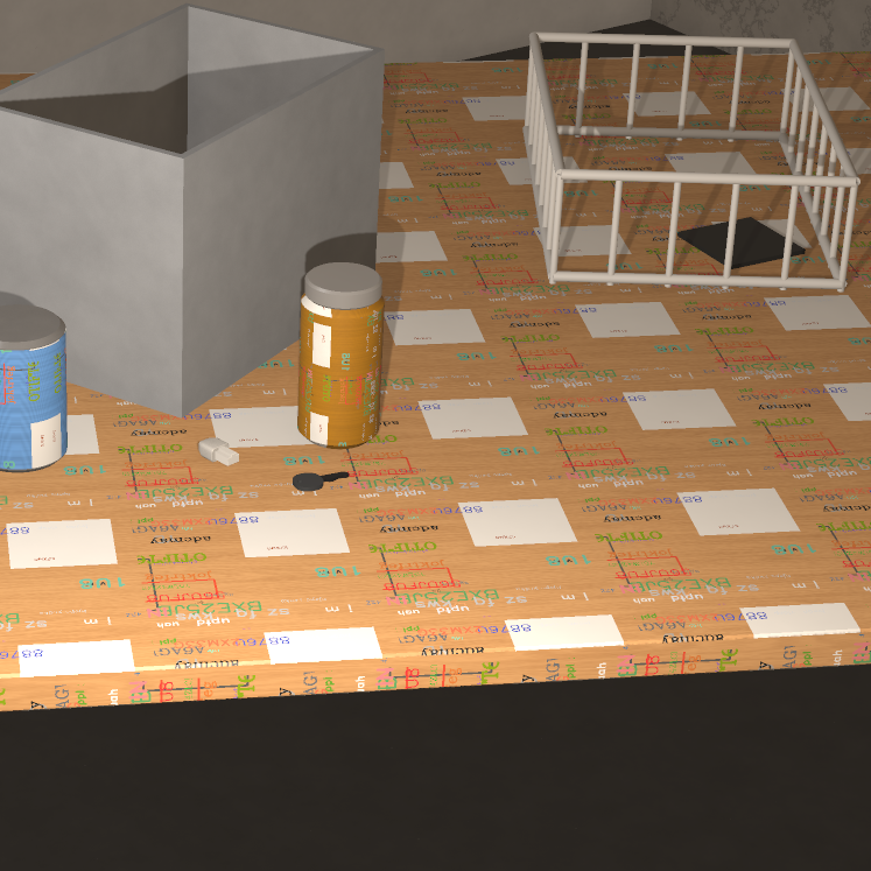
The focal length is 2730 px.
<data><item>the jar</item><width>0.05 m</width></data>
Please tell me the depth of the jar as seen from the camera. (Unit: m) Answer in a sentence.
The camera is 1.66 m from the jar.
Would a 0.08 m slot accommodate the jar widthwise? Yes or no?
Yes.
